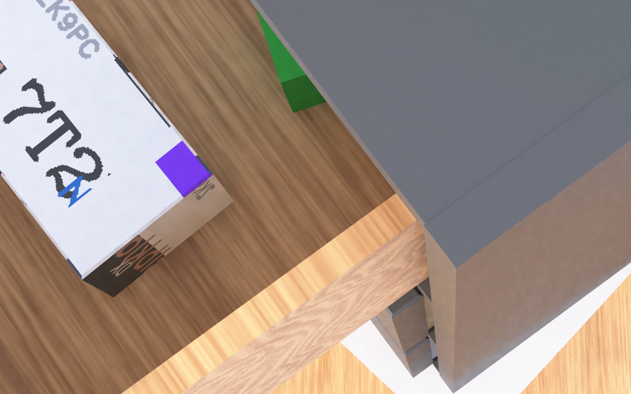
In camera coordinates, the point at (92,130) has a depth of 39.5 centimetres.
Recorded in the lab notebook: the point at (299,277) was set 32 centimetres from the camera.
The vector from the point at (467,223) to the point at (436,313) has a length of 13.8 centimetres.
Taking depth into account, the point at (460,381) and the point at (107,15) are 26.8 centimetres apart.
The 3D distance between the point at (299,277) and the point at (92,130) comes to 9.7 centimetres.
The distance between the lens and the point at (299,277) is 32 centimetres.
